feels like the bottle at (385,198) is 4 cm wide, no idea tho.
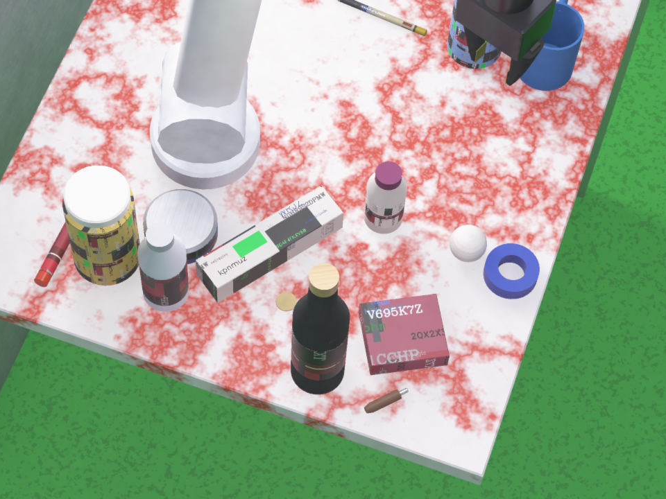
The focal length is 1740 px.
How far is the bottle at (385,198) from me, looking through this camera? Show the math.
Physical size: about 4.5 cm
Endpoints: (365, 195), (405, 200)
Apparent size = sqrt((405 - 365)^2 + (200 - 195)^2) = 40 px
Distance = focal length * physical size / apparent size = 1740 * 4.5 / 40 = 195.8 cm
